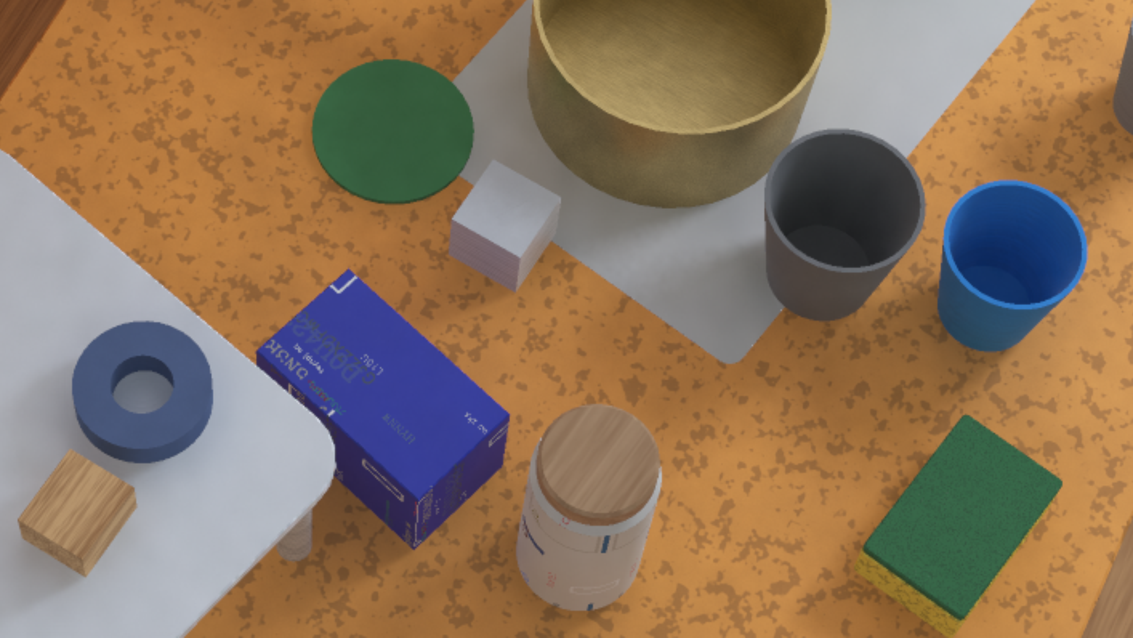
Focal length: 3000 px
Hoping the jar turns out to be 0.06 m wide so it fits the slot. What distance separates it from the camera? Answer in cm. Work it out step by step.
True size ~ 6.6 cm
Edges: (524, 496), (651, 518)
Size in pixels = sqrt((651 - 524)**2 + (518 - 496)**2) = 129 px
Distance from the camera = focal length * true size / size in pixels = 3000 * 6.6 / 129 = 153.5 cm
